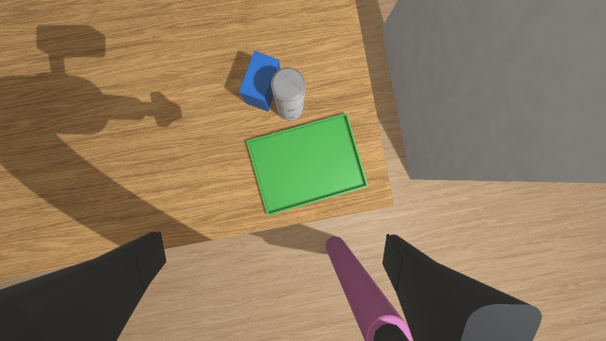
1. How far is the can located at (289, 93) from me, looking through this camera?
Roughly 372 mm.
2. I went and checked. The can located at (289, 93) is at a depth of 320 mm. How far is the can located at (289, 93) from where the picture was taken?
I'll go with the given 320 mm.
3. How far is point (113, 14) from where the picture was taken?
It's 430 mm away.
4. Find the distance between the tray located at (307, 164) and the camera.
Depth: 431 mm.
